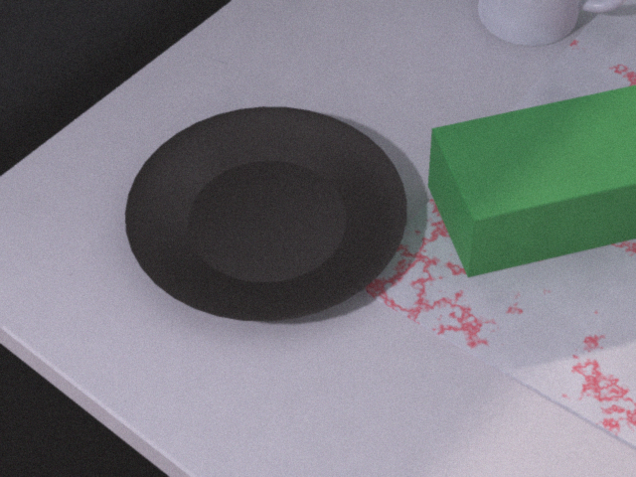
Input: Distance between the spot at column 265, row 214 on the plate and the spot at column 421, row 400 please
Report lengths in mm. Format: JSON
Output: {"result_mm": 181}
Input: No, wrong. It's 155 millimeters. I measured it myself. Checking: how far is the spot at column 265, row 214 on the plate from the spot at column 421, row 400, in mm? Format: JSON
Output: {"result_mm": 155}
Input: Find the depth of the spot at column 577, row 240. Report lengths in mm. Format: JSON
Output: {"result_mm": 775}
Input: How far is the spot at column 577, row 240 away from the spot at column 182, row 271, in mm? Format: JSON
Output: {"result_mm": 228}
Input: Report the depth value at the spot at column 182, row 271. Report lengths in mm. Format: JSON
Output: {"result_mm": 767}
